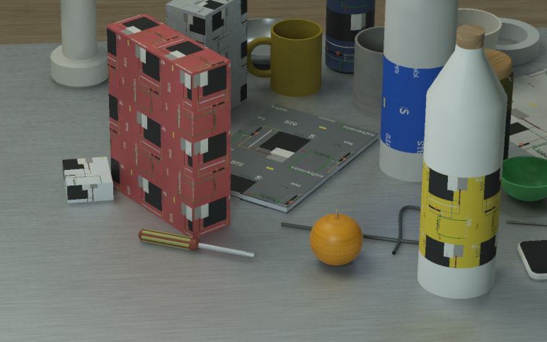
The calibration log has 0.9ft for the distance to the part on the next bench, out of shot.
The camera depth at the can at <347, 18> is 9.3ft.
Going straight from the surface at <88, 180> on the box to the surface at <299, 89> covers 1.3ft.
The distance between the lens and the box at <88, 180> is 8.4ft.
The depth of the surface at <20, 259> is 8ft.
